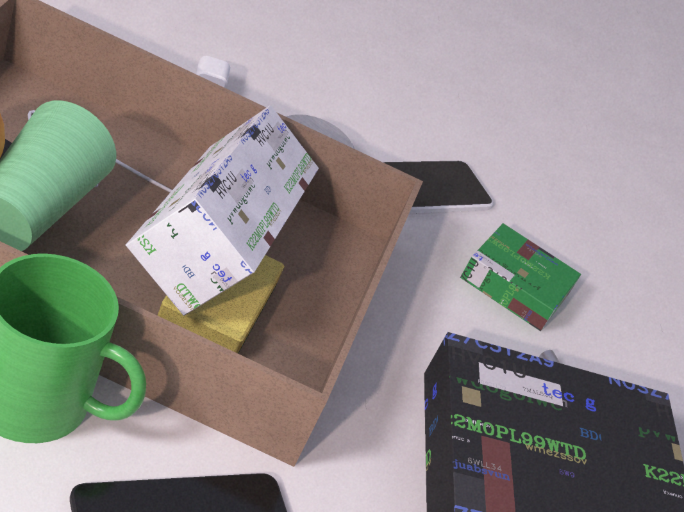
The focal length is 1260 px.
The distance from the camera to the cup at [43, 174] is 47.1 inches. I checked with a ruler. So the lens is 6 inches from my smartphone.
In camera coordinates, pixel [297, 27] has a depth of 69.9 inches.
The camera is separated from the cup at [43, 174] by 47.1 inches.
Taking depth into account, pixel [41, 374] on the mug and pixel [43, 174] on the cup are 9.1 inches apart.
